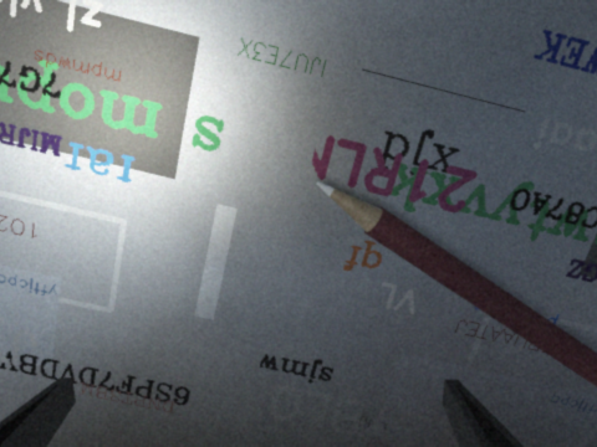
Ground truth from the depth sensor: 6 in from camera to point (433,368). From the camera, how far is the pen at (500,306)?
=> 5 in
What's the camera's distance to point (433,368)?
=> 6 in
